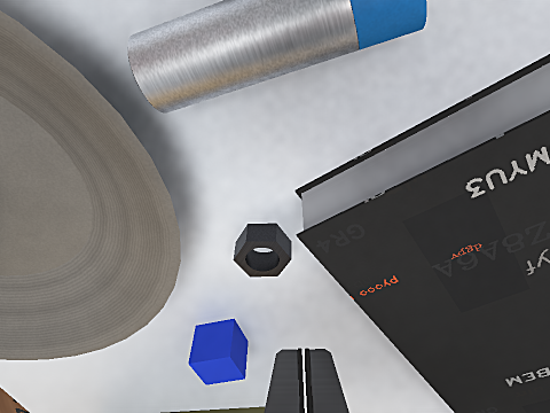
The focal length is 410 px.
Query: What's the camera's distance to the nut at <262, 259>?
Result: 16.3 cm.
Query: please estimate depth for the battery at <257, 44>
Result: 9.4 cm.
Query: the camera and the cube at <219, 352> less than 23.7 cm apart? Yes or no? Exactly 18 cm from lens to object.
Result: Yes.
